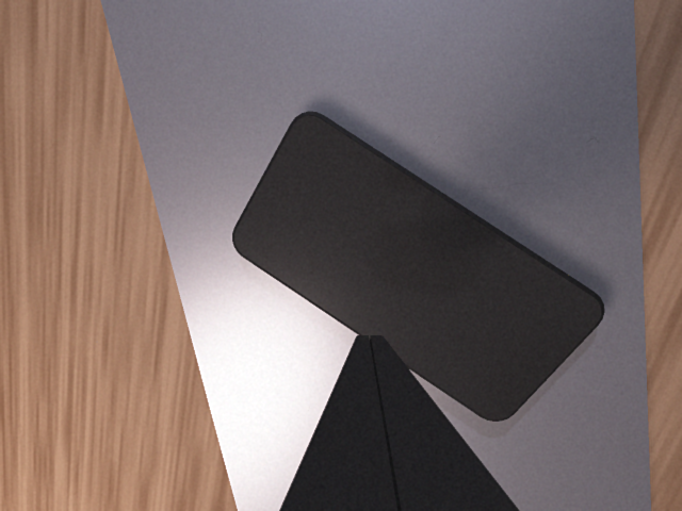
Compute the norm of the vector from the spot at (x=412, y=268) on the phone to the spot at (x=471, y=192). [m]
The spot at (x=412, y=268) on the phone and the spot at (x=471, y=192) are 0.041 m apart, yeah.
0.041 m

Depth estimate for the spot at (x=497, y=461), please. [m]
~0.189 m

